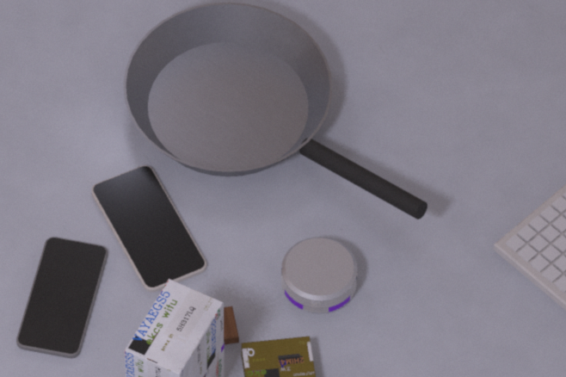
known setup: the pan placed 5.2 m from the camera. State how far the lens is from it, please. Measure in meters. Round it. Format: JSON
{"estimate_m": 5.2}

